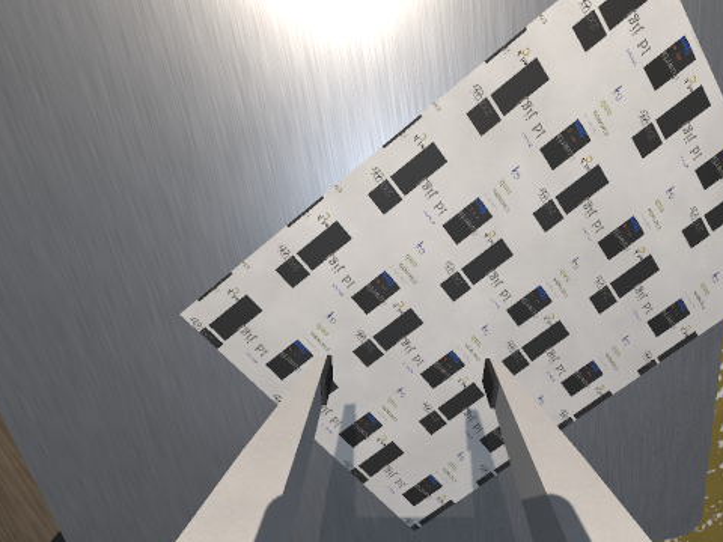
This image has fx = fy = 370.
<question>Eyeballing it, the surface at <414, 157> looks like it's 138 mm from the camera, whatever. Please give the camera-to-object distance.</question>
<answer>188 mm</answer>
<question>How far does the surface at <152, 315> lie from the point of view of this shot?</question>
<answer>213 mm</answer>
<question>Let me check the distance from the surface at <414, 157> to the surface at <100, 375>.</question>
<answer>210 mm</answer>
